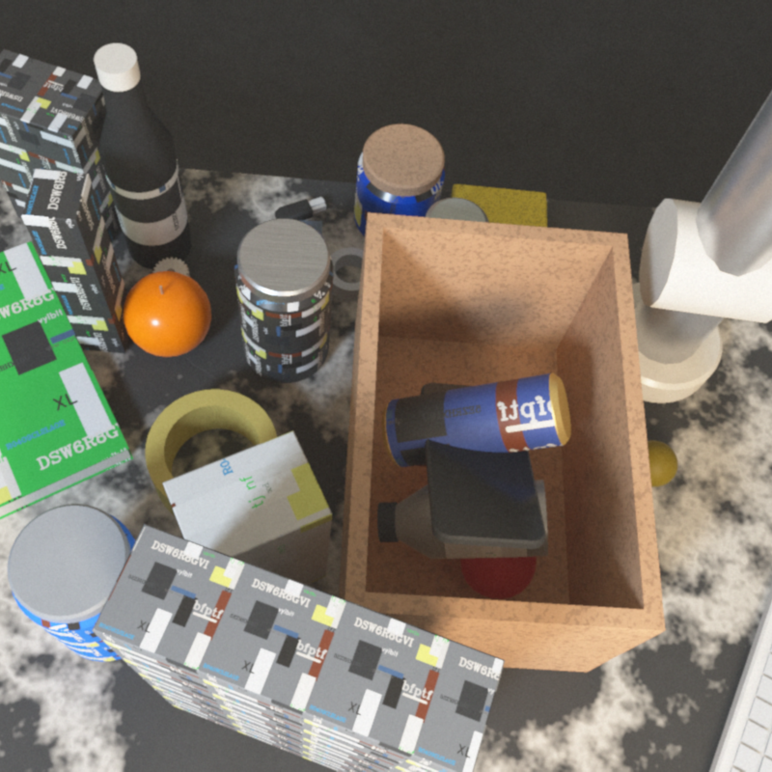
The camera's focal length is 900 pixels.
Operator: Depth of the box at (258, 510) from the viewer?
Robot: 57.8 centimetres
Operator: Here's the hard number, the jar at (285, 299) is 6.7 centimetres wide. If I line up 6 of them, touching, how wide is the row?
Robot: 40.2 centimetres
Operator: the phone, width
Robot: 7.2 centimetres
